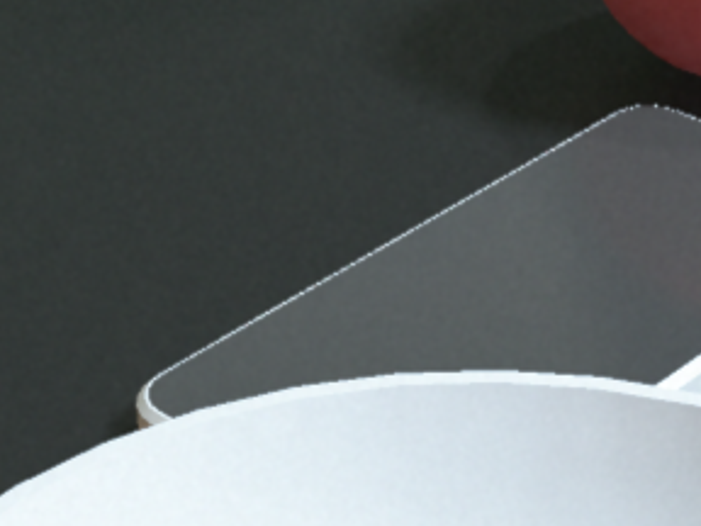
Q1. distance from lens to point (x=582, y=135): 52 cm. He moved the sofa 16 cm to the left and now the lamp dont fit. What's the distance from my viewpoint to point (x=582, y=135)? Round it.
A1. 52 cm

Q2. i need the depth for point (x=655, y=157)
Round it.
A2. Approximately 51 cm

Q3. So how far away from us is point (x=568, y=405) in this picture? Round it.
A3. Approximately 38 cm

